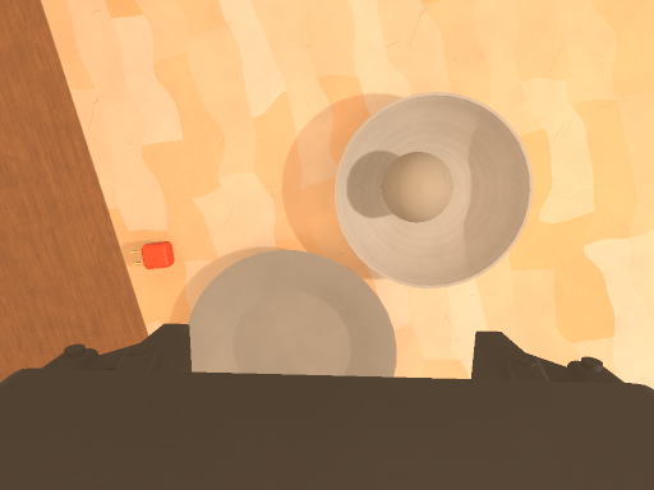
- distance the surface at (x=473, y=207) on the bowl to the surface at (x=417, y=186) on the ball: 0.1 metres.
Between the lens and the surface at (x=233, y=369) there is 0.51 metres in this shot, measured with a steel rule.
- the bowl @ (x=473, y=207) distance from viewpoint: 0.46 metres.
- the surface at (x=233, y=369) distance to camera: 0.51 metres.
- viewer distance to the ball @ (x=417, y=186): 0.4 metres.
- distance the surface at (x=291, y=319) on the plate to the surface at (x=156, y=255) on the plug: 0.15 metres.
